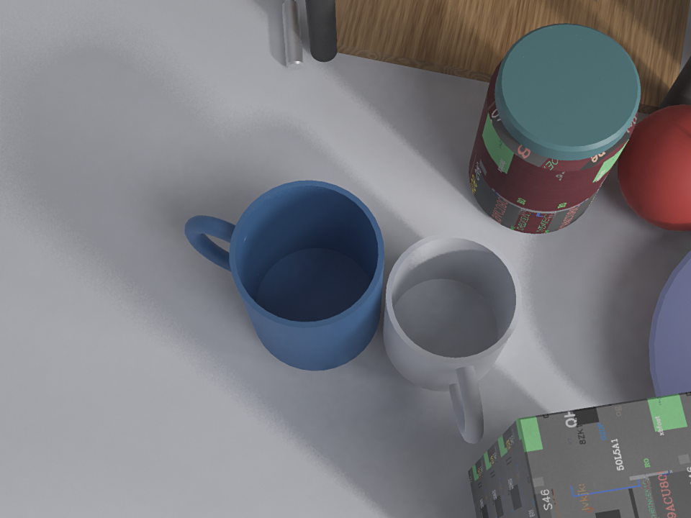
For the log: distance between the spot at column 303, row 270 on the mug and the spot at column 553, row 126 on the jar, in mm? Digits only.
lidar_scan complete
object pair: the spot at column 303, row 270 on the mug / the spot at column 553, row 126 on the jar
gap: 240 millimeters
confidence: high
240
